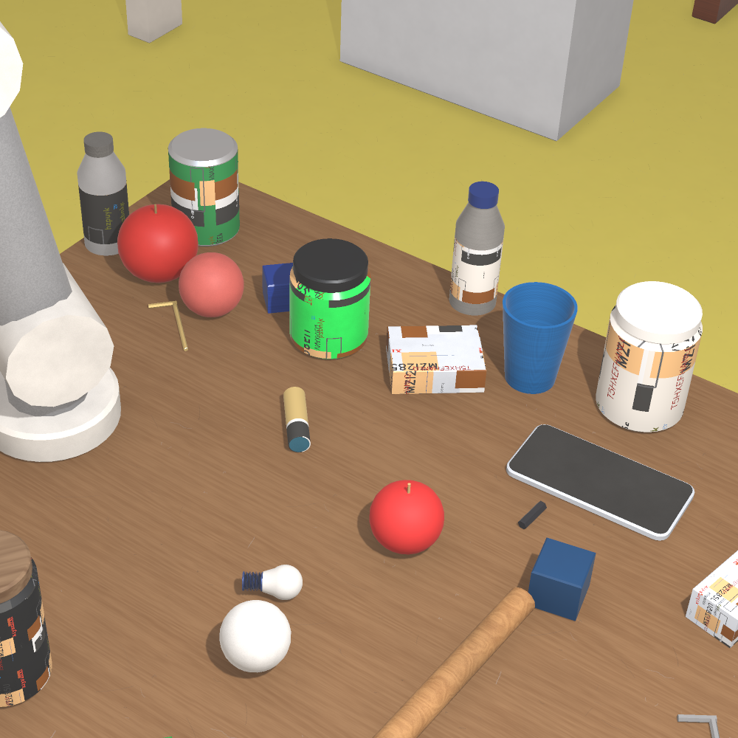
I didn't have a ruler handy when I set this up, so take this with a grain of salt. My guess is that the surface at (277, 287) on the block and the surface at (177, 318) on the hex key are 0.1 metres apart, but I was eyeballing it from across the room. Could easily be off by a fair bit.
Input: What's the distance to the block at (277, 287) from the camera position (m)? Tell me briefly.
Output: Depth: 1.52 m.
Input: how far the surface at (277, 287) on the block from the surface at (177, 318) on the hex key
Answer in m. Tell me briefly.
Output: It's about 0.11 m.
